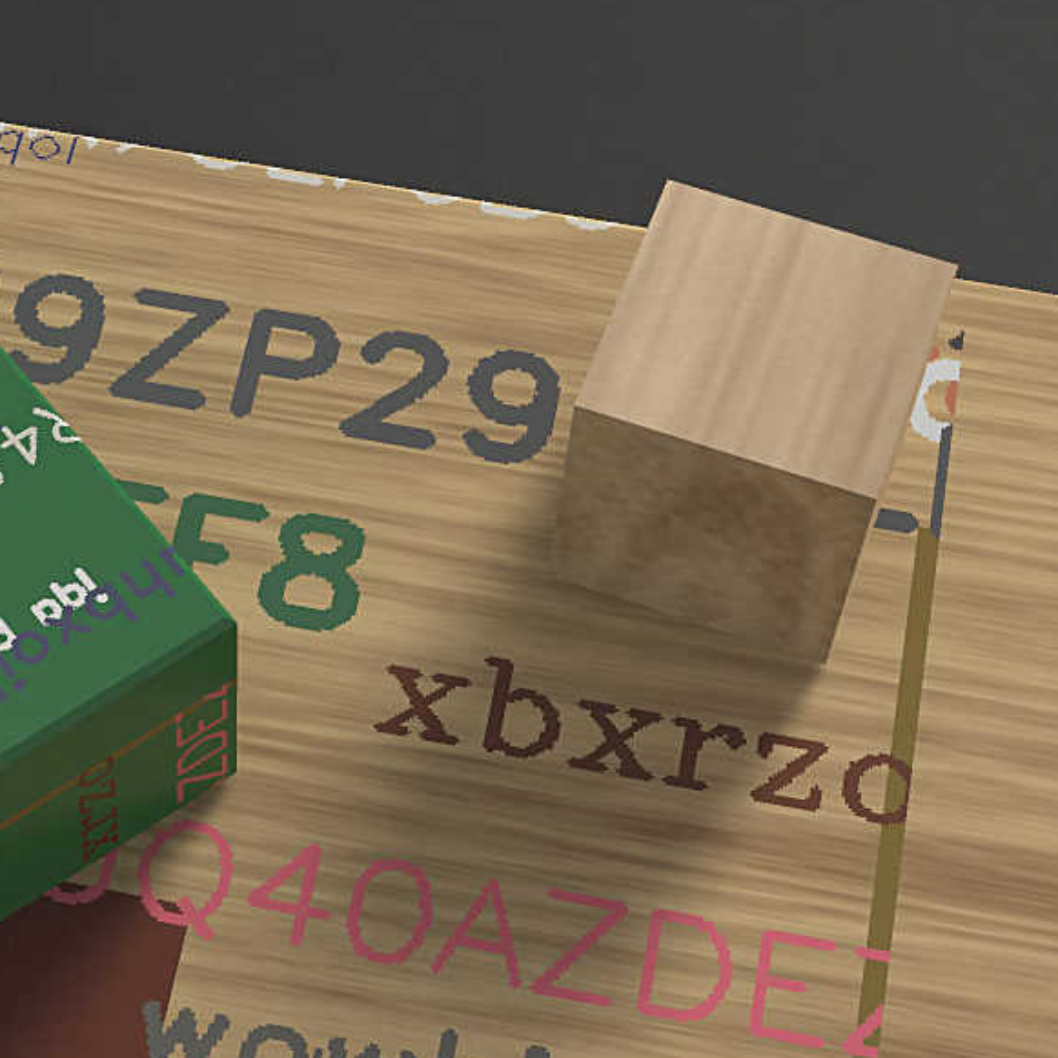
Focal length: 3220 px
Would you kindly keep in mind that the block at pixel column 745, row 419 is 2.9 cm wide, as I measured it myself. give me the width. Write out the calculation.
True span = 2.9 cm (your figure)
So the width is 2.9 cm.
